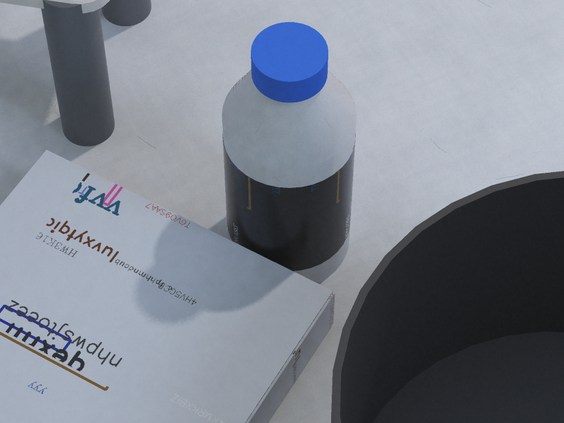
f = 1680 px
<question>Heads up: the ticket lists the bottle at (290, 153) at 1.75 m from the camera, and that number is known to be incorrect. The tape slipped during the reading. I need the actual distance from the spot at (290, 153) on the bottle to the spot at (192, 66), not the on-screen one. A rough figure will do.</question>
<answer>0.16 m</answer>
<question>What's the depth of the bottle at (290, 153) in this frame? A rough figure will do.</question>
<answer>0.66 m</answer>
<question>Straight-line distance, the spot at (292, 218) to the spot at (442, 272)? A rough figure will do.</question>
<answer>0.07 m</answer>
